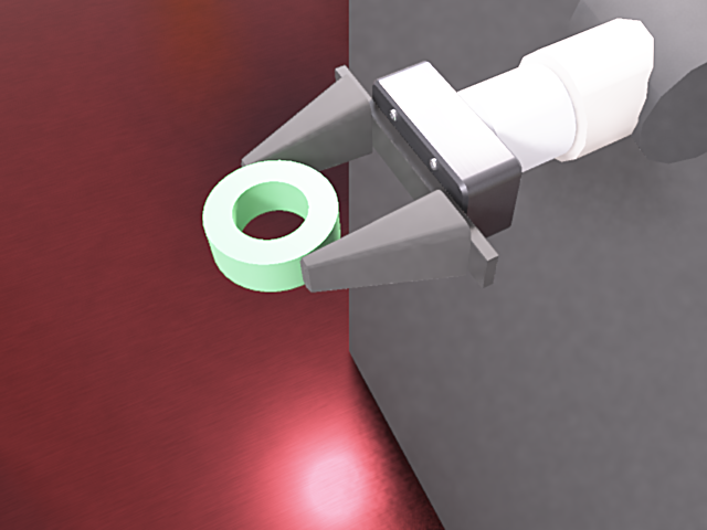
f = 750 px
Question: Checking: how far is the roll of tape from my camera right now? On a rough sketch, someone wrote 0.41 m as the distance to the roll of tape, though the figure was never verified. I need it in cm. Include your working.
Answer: Physical span ≈ 5.3 cm
Endpoints: (211, 245), (337, 206)
Apparent span = sqrt((337 - 211)^2 + (245 - 206)^2) = 132 px
Distance from the camera = focal length * physical span / apparent span = 750 * 5.3 / 132 = 30.1 cm
